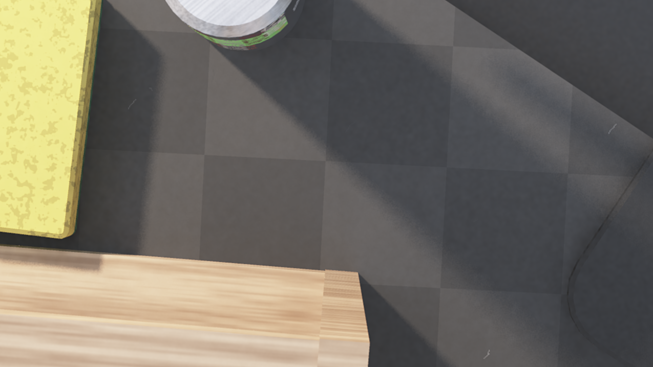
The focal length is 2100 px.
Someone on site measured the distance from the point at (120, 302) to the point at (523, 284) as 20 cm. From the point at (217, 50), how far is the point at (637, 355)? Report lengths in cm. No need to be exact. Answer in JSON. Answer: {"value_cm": 26}
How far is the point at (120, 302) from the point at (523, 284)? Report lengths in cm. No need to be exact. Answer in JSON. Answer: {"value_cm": 20}
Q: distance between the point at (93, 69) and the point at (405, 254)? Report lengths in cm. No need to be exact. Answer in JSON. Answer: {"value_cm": 18}
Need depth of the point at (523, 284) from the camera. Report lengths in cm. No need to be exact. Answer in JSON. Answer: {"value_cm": 105}
